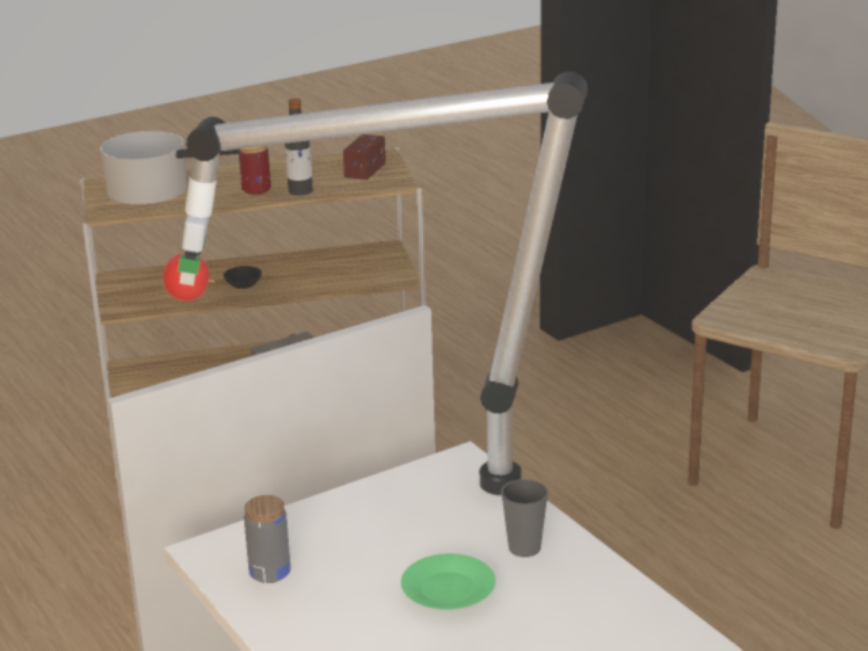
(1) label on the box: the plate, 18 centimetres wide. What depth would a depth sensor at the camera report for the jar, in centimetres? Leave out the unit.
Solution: 306
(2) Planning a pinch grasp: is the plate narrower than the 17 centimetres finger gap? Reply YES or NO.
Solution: NO.
